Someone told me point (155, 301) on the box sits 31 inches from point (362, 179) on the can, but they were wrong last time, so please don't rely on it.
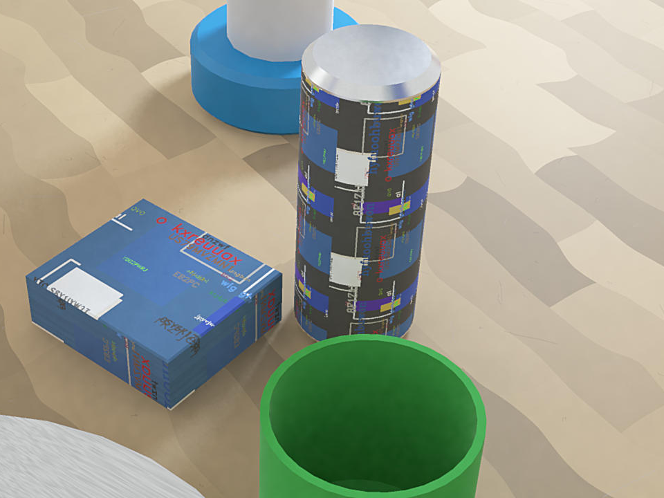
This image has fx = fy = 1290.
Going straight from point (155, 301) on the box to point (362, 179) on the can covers 4.1 inches.
